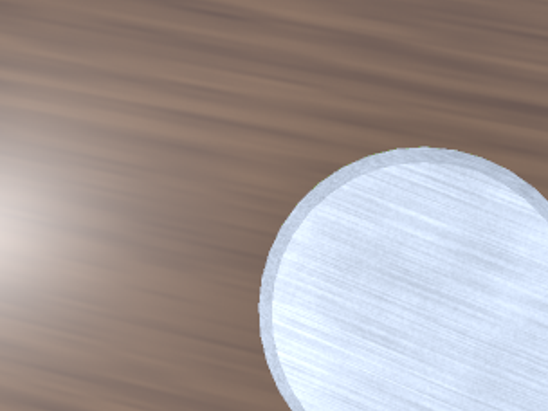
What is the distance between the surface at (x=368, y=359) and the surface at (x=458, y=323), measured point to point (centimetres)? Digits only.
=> 2.4
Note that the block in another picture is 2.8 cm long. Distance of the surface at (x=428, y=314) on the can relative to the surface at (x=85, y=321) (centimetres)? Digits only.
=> 10.9
